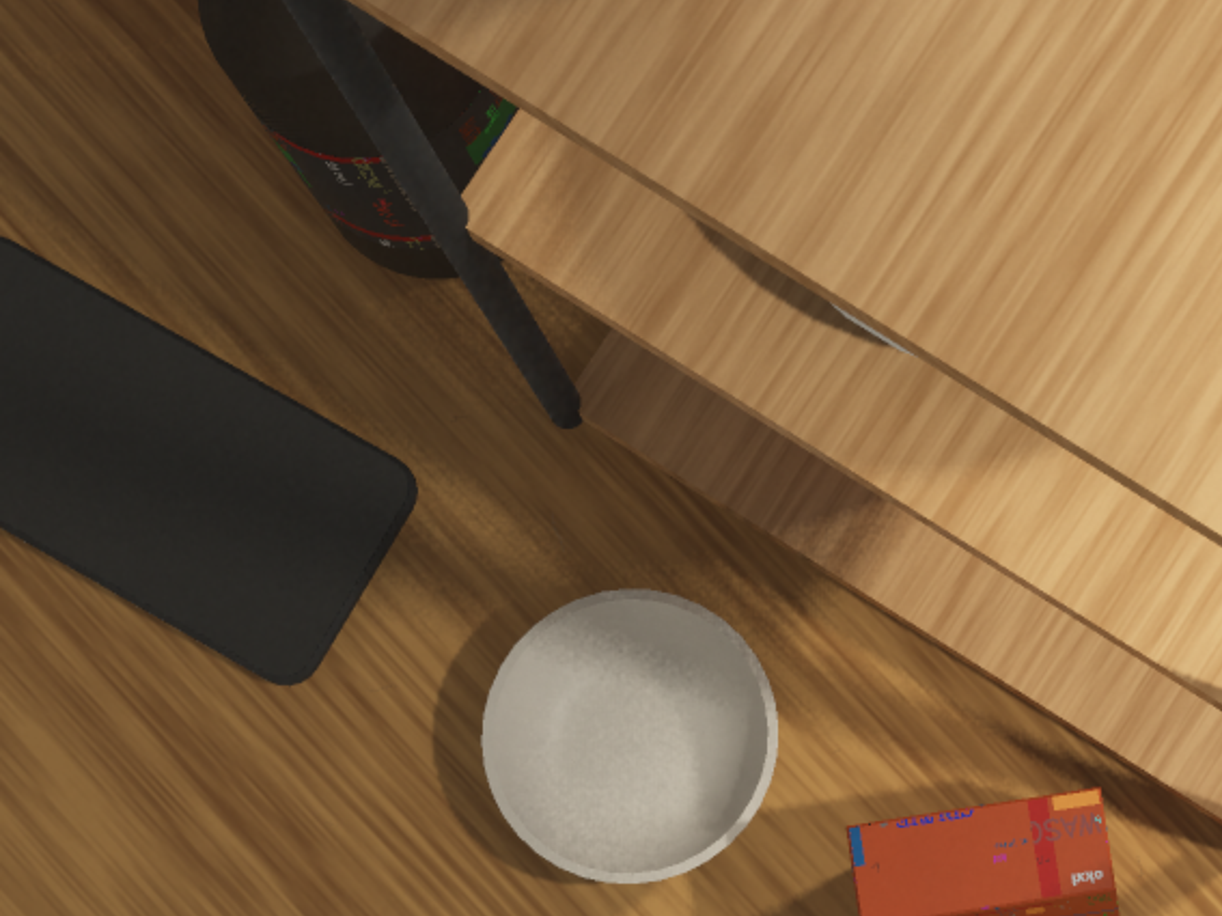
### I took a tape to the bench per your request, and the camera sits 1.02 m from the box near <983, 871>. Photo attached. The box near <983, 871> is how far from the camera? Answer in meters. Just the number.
1.02

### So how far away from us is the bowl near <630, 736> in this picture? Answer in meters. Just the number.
1.09

